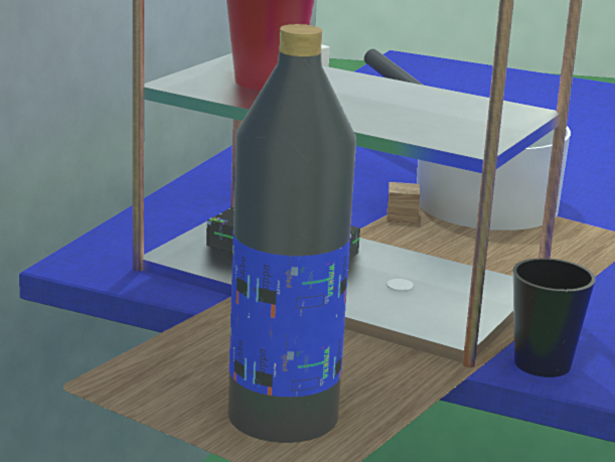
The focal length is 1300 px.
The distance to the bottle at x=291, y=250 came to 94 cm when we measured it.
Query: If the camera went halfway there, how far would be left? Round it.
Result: 47 cm
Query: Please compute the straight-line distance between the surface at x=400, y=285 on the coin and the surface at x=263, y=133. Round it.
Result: 37 cm
